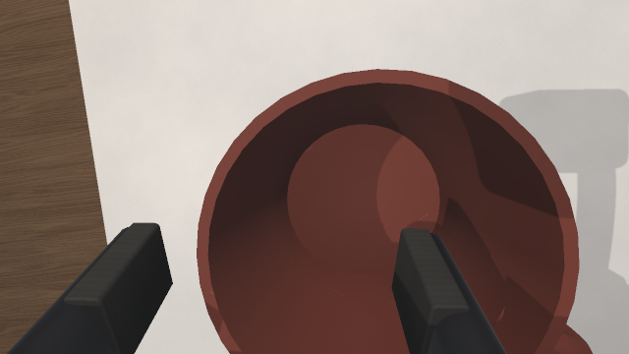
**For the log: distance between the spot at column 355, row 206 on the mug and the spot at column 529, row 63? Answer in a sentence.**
Between the spot at column 355, row 206 on the mug and the spot at column 529, row 63, the distance is 4.5 inches.

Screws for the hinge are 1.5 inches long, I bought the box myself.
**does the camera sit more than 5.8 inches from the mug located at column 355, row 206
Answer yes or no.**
Yes

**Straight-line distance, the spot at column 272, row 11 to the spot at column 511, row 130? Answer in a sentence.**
From the spot at column 272, row 11 to the spot at column 511, row 130 it is 5.8 inches.

